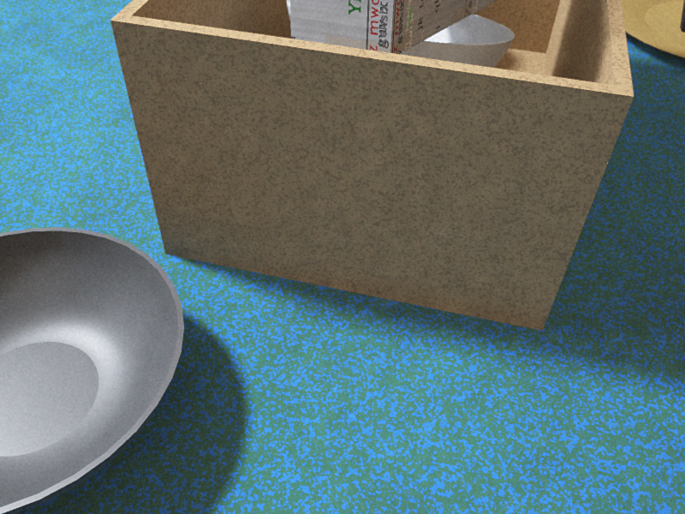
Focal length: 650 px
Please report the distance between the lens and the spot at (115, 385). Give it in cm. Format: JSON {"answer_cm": 37.1}
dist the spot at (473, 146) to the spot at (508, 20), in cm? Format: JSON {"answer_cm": 38.5}
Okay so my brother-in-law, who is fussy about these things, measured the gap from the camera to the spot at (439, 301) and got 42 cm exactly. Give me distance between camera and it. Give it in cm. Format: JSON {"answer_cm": 42}
